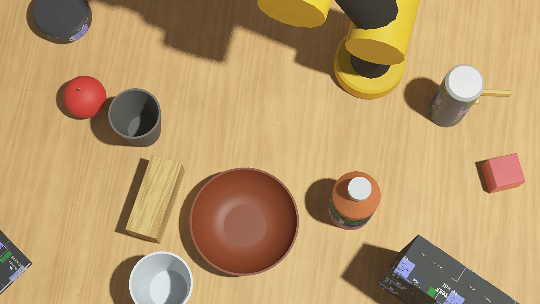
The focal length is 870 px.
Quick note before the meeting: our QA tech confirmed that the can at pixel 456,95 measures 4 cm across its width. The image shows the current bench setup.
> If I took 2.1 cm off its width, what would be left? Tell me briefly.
It works out to 1.9 cm.
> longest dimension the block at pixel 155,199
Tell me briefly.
8.8 cm end to end.
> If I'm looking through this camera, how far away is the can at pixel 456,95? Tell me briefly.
That's 89.1 cm.
